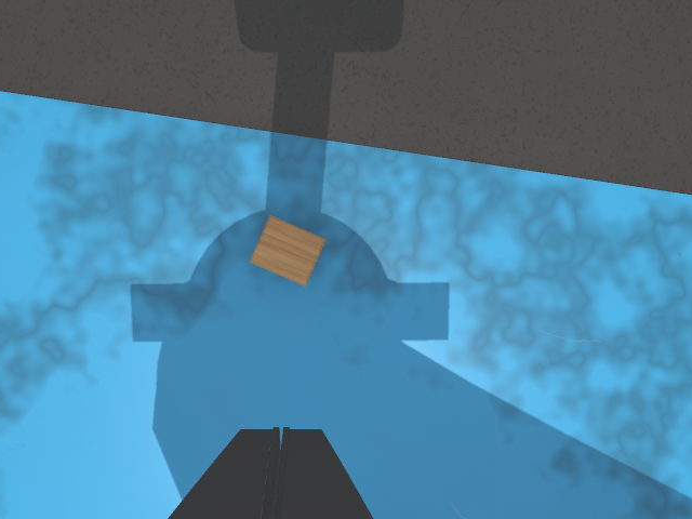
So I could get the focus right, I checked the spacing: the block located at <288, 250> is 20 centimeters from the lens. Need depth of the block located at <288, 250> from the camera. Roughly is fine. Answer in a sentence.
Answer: Seen from the camera, the block located at <288, 250> lies at a depth of 20 centimeters.
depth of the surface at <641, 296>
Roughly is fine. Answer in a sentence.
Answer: The range from the camera to the surface at <641, 296> is 22 centimeters.
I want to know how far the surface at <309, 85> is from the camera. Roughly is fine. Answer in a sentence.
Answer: Along the camera's viewing axis, the surface at <309, 85> is 21 centimeters out.
